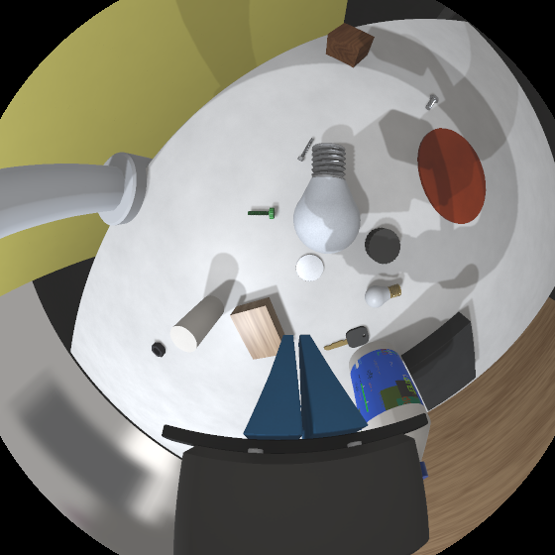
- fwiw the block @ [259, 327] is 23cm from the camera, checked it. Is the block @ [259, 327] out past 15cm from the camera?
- yes
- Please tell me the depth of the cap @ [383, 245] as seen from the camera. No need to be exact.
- 19cm
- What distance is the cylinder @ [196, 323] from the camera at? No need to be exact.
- 19cm
